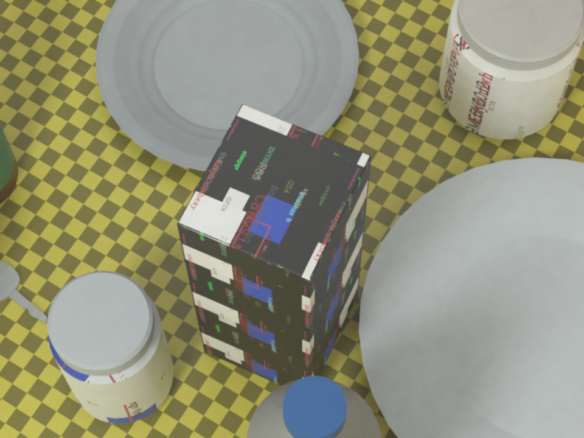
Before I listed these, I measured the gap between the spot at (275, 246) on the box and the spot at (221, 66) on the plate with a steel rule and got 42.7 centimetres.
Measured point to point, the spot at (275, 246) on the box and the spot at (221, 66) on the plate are 42.7 centimetres apart.
